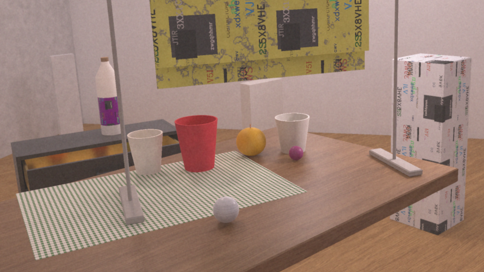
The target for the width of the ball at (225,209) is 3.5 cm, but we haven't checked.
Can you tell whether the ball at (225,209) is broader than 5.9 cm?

nope

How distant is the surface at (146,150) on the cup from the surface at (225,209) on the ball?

around 31.7 cm

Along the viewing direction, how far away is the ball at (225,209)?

around 87.4 cm

